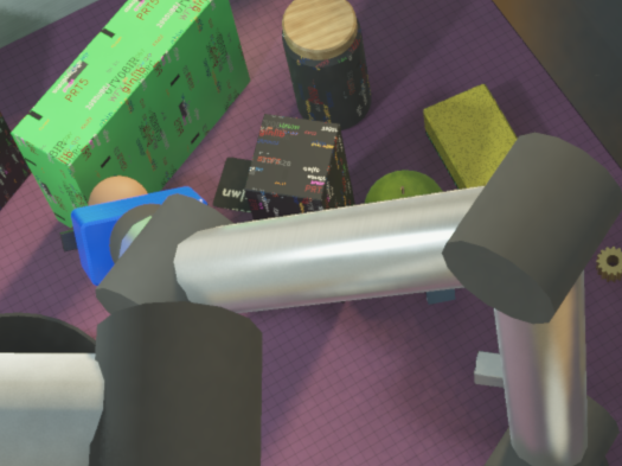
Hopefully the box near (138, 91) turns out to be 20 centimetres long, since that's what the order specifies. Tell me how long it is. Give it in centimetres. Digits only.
24
